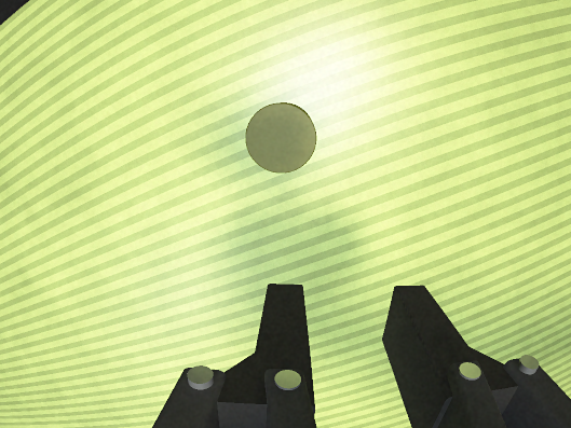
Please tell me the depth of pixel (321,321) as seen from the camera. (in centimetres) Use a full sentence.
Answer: Pixel (321,321) sits 27.6 centimetres from the camera.
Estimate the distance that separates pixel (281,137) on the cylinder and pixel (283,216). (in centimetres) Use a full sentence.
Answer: Measured in 3D, the distance from pixel (281,137) on the cylinder to pixel (283,216) is 6.8 centimetres.
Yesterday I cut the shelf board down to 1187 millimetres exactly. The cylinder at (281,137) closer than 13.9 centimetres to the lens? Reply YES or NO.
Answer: NO
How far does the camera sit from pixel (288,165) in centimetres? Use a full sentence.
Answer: The range from the camera to pixel (288,165) is 20.3 centimetres.
